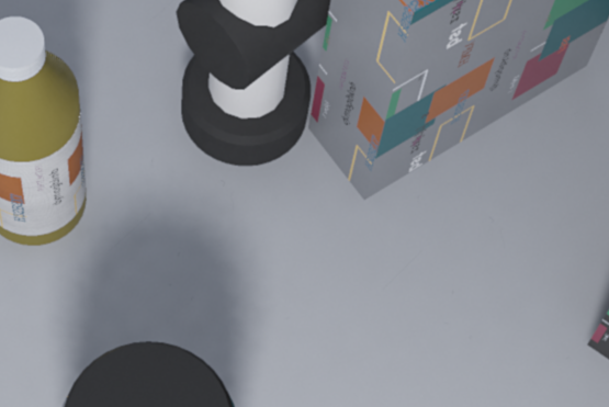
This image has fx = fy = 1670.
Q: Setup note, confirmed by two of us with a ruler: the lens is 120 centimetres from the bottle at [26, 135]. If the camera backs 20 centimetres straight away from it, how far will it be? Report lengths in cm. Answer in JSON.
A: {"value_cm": 140}
